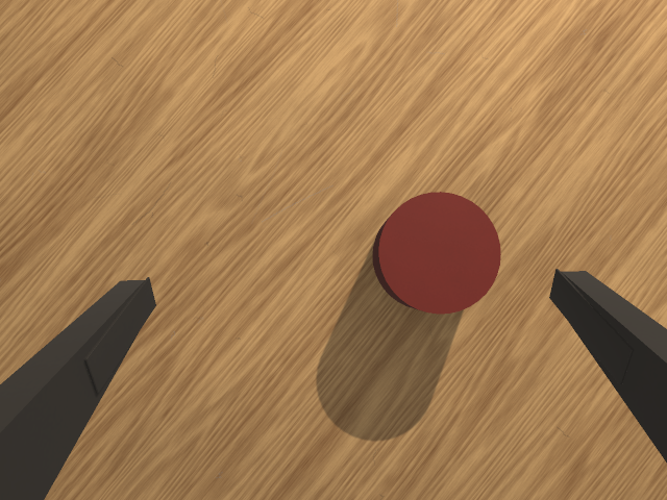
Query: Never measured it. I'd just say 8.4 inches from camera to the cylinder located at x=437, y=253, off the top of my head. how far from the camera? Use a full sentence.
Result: The depth of the cylinder located at x=437, y=253 is 7 inches.
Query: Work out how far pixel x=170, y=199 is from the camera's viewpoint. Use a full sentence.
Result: Pixel x=170, y=199 sits 8.1 inches from the camera.
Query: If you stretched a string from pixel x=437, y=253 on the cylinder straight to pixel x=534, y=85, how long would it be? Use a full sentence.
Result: Pixel x=437, y=253 on the cylinder and pixel x=534, y=85 are 4 inches apart.
